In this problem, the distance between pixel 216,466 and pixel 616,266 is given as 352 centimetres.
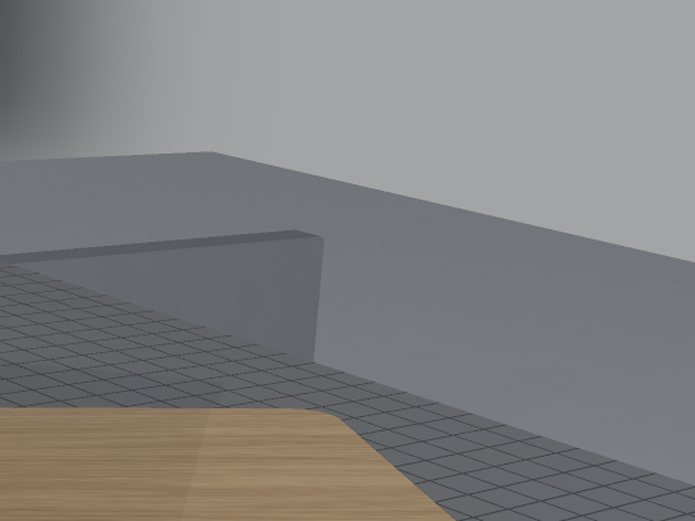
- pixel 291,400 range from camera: 57.7 centimetres
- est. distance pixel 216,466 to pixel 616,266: 352 centimetres
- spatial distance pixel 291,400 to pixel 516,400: 230.1 centimetres
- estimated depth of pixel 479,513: 48.8 centimetres
